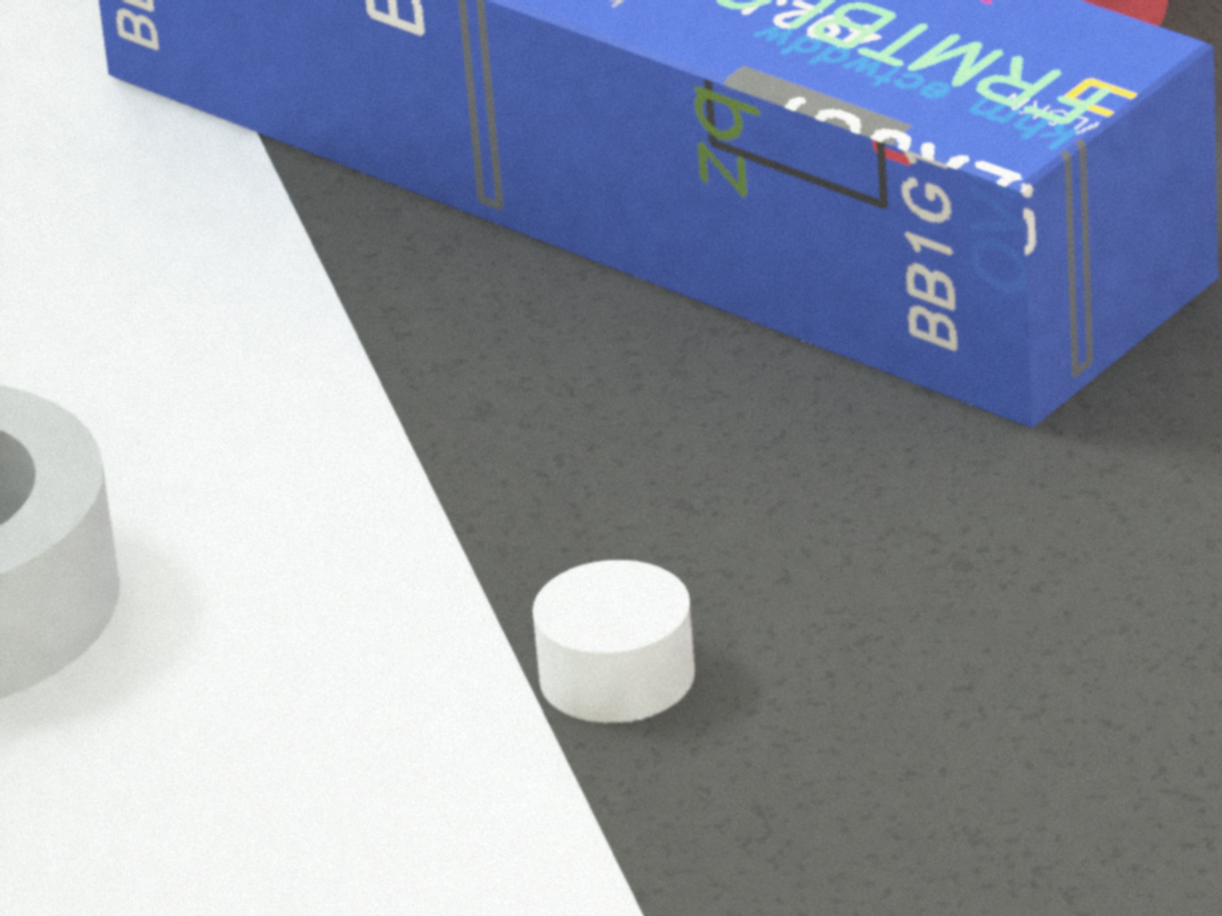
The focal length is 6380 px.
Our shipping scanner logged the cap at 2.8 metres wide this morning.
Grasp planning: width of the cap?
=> I think there's been a mix-up: it looks like 0.02 metres, not 2.8 metres.
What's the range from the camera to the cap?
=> ~0.813 metres.
